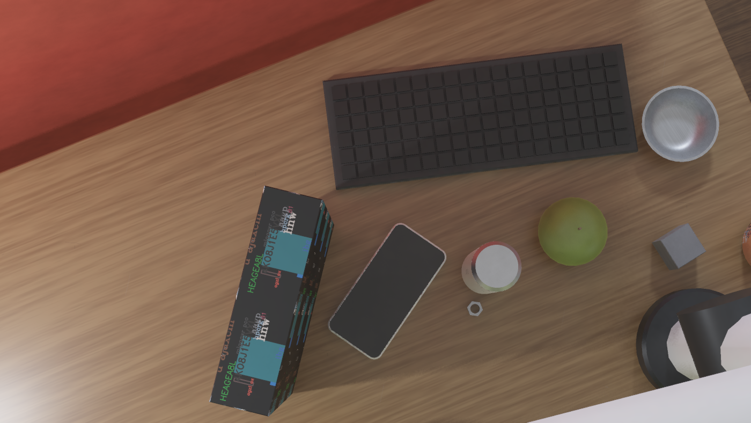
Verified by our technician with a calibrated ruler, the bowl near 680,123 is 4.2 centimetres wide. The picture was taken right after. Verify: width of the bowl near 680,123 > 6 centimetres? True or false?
False.
